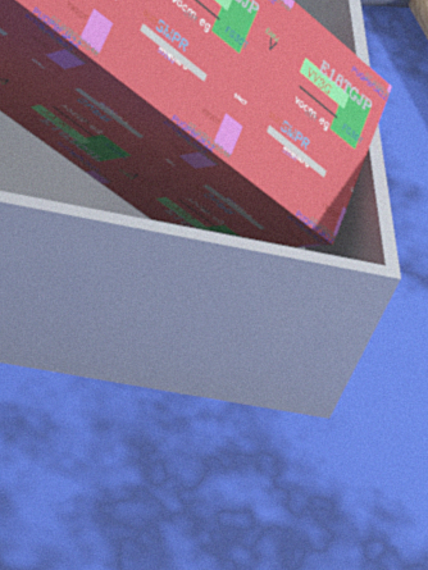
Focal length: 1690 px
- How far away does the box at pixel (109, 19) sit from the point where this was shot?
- approx. 54.3 centimetres
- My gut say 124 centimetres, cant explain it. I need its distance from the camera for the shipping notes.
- approx. 54.3 centimetres
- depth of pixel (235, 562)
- approx. 56.5 centimetres
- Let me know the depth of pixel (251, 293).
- approx. 57.4 centimetres
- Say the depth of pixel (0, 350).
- approx. 59.1 centimetres
